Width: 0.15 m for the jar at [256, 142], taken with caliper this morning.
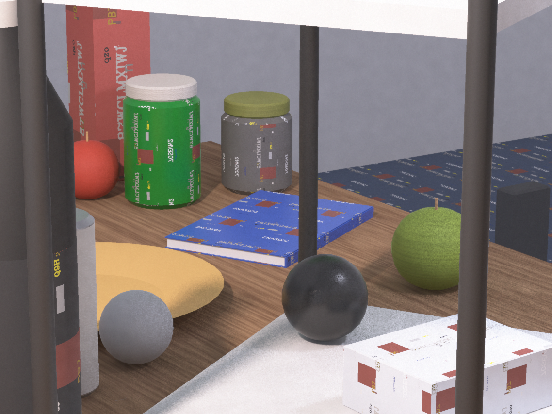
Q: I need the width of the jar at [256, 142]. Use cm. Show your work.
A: Real span: about 15.0 cm (given)
So the width is 15.0 cm.
